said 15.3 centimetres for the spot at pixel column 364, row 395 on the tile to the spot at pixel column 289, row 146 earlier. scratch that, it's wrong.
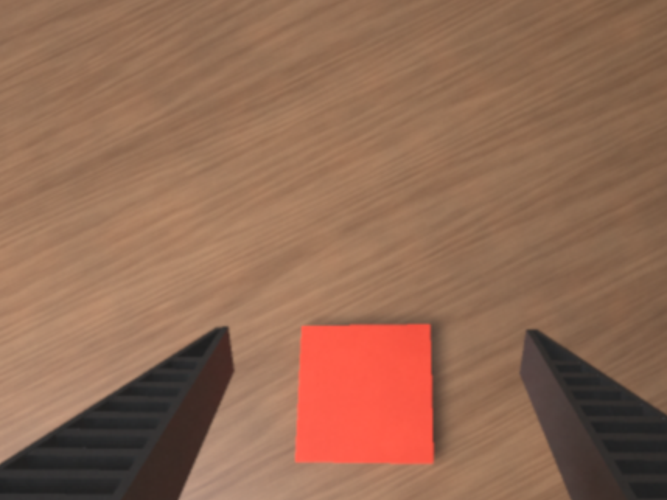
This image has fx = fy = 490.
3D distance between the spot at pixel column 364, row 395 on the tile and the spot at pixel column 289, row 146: 11.2 centimetres.
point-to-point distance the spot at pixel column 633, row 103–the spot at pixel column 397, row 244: 11.5 centimetres.
